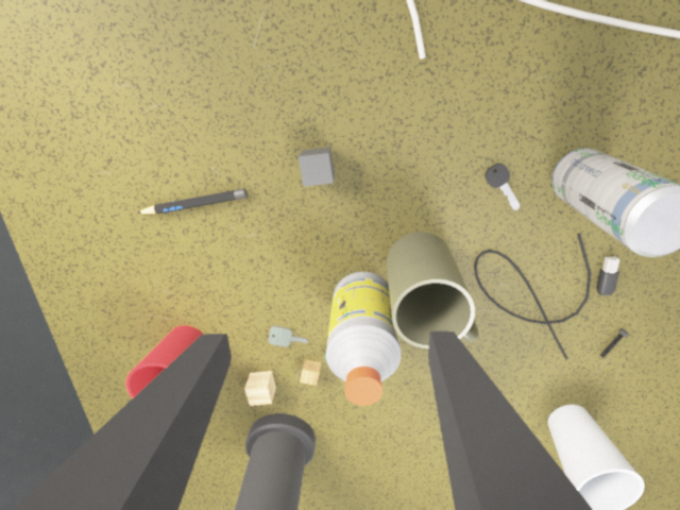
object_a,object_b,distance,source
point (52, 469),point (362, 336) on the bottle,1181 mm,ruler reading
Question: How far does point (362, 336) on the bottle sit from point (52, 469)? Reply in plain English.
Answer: 1181 mm

